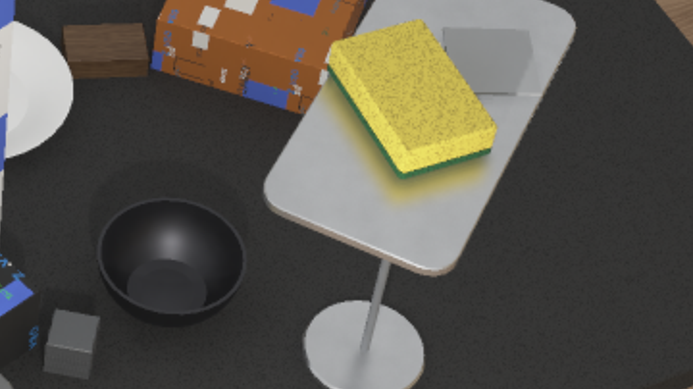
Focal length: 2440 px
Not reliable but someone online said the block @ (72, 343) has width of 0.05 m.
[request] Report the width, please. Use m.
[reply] 0.04
